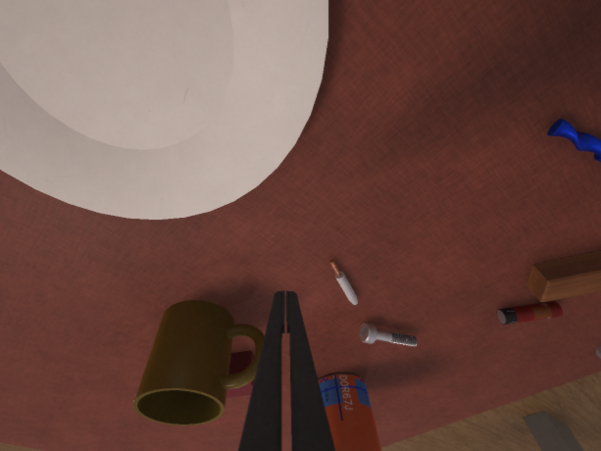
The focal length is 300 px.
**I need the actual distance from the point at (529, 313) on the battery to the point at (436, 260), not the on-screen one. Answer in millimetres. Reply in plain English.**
It comes to 118 millimetres.

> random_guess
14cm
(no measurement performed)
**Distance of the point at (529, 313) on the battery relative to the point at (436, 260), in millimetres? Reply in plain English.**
About 118 millimetres, straight-line.

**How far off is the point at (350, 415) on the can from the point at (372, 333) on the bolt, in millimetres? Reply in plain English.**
I get 104 millimetres.

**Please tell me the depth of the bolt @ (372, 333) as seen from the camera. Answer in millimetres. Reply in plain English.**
I'd say 289 millimetres.

